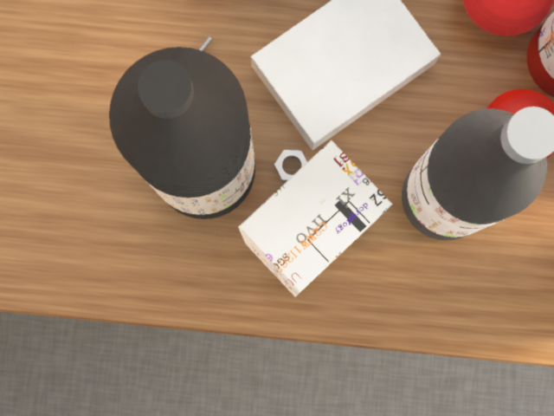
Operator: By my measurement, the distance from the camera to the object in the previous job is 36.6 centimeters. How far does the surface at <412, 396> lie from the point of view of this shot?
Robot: About 159.7 centimeters.
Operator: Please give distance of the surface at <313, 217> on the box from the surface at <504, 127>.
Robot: Around 16.8 centimeters.
